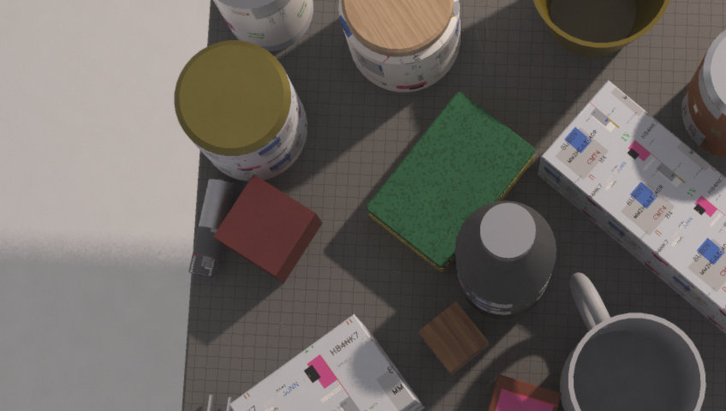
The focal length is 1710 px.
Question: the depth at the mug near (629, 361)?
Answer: 44.7 inches.

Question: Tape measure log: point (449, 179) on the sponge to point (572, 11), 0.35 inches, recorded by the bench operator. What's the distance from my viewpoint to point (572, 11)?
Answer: 46.1 inches.

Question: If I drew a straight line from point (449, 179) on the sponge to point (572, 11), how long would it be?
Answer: About 5.9 inches, going by the photo. Is 0.35 inches a typo?

